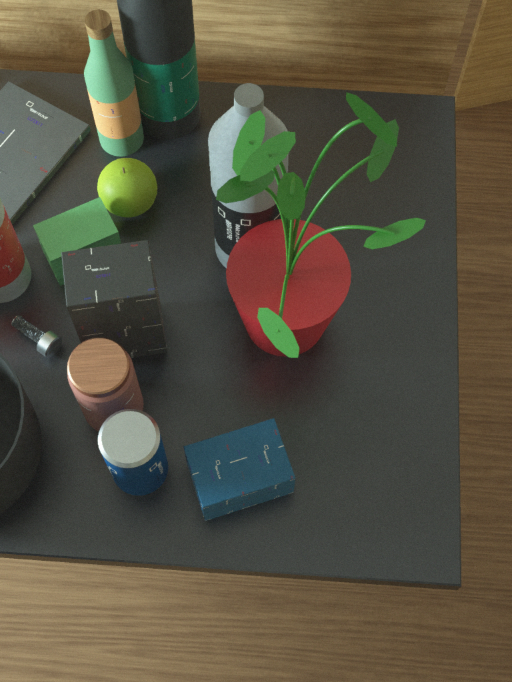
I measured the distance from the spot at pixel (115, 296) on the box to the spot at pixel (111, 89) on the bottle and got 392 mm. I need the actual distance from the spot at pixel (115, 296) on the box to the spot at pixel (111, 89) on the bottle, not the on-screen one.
392 mm
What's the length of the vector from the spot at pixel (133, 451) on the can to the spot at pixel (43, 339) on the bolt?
approximately 308 mm
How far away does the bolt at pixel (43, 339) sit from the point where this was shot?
approximately 1590 mm
